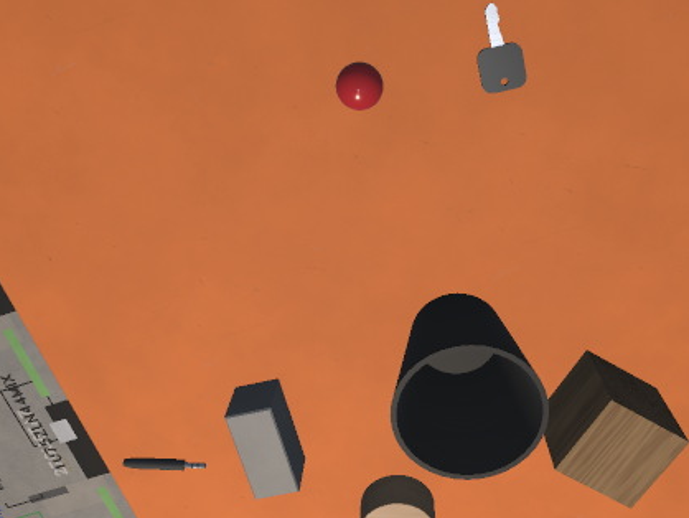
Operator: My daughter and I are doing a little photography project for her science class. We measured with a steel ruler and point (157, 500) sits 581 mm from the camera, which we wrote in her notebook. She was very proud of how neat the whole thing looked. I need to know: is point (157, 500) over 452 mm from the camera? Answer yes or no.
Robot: Yes.
